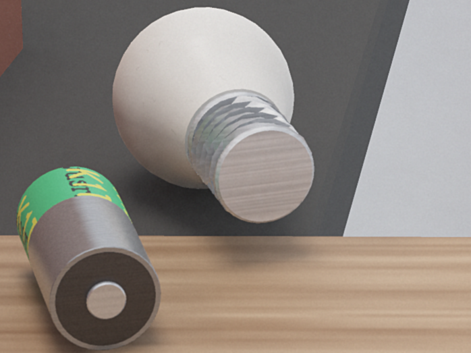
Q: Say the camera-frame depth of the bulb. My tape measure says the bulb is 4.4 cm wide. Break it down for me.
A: True size ≈ 4.4 cm (as stated)
Edges: (183, 186), (263, 31)
Size in pixels = √((263 - 183)² + (186 - 31)²) = 174 px
Focal length ≈ 3340 px
Depth = focal length · true size / size in pixels = 3340 · 4.4 / 174 = 84.5 cm
